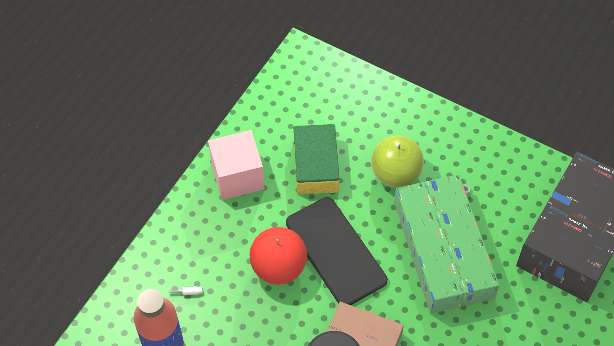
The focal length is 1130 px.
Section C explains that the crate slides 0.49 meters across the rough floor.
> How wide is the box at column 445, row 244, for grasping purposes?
Roughly 0.09 meters
